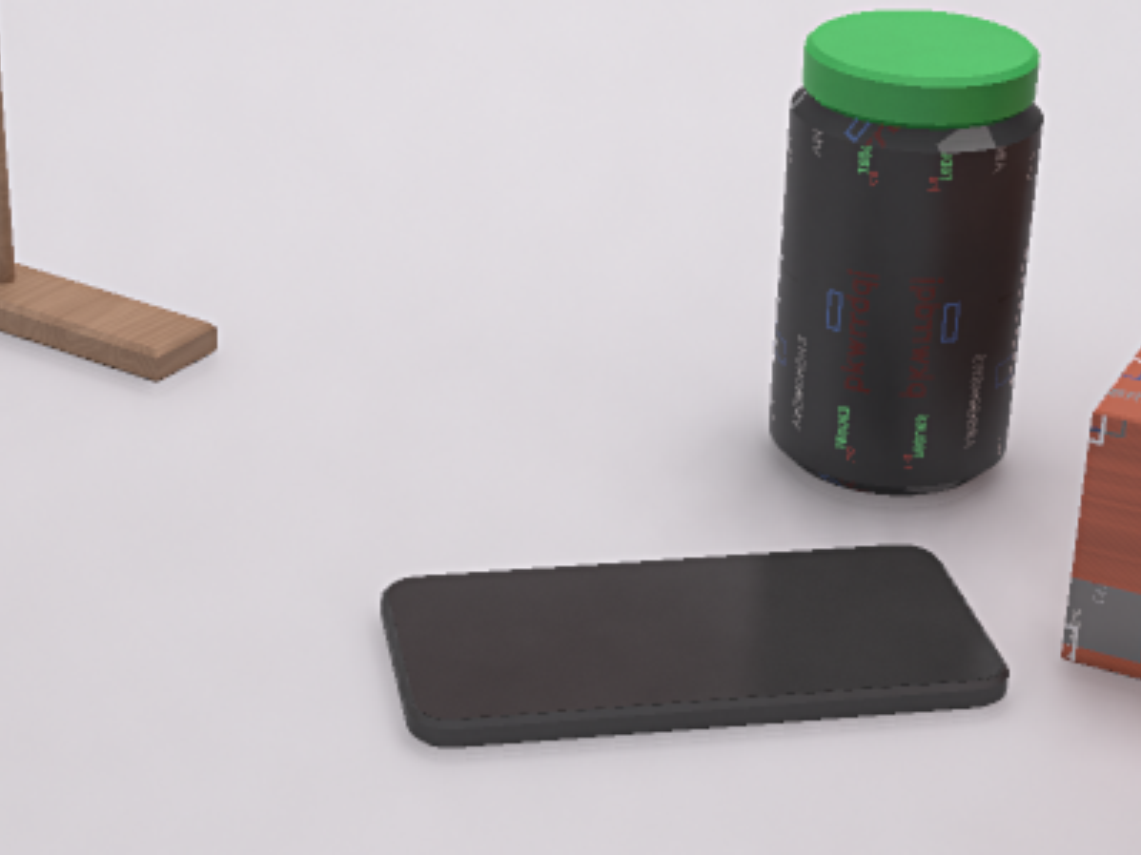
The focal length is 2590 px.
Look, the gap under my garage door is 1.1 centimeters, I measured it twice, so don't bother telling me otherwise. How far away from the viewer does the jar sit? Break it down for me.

Actual size ≈ 6.9 cm
Opposite edges: (783, 243), (1025, 260)
Size in pixels = √((1025 - 783)² + (260 - 243)²) = 243 px
Depth = focal length × actual size / size in pixels = 2590 × 6.9 / 243 = 73.5 cm
